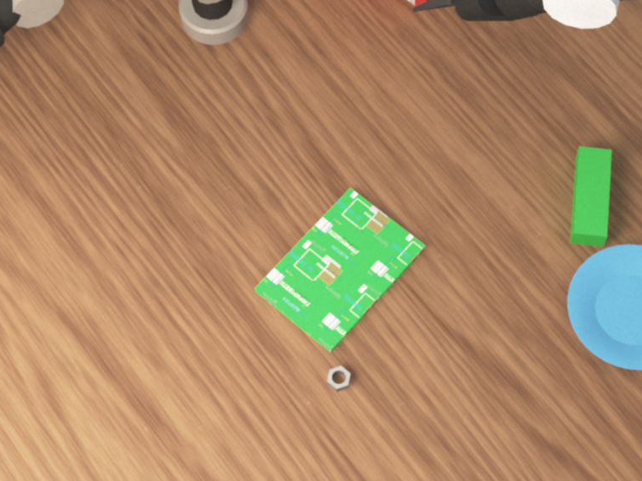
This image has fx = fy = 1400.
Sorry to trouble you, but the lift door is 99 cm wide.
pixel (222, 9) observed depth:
185 cm
